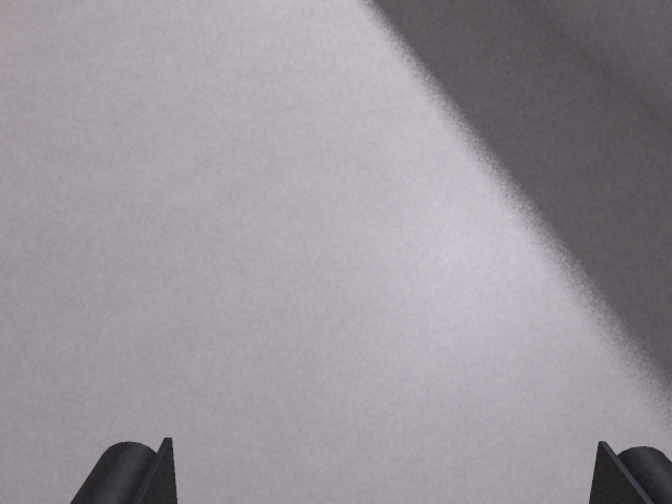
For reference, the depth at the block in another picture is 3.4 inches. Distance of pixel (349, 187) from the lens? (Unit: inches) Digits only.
24.5
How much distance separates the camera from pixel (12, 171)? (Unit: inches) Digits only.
25.3
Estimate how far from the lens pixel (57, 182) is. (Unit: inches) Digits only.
24.8
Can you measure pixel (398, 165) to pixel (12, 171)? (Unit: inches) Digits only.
17.8
